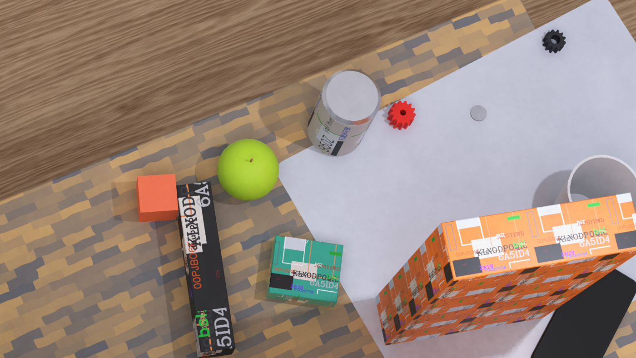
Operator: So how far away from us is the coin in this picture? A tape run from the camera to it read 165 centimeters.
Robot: Depth: 165 centimeters.
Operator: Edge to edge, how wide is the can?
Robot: 6 centimeters
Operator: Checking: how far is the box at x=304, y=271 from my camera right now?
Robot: 155 centimeters from the camera.
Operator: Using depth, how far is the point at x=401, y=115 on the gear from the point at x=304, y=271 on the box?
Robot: 20 centimeters
